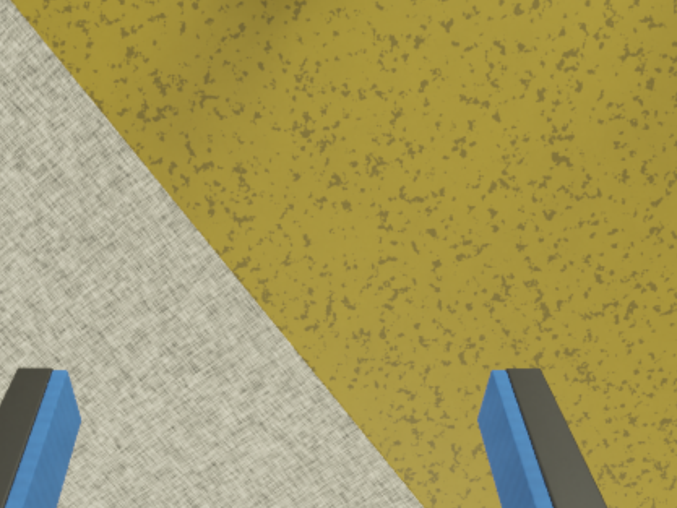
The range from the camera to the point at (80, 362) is 1.401 metres.
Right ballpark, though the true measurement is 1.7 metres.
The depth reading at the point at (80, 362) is 1.7 metres.
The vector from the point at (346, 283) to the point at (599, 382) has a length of 0.248 metres.
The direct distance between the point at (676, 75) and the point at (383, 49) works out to 0.235 metres.
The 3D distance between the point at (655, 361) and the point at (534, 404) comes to 0.581 metres.
